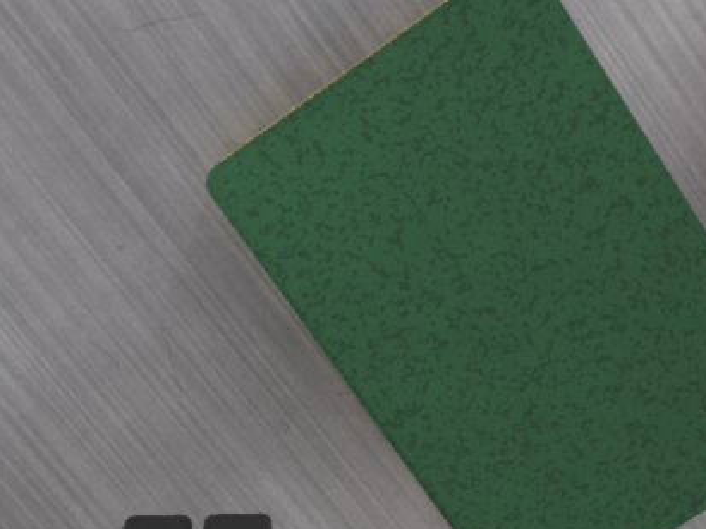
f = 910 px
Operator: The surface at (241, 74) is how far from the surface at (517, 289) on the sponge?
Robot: 6 centimeters
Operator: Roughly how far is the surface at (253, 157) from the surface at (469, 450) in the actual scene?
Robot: 6 centimeters
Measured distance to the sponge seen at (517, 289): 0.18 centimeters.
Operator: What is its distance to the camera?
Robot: It looks closer to 14 centimeters, so I'd double-check that 0.18 centimeters.
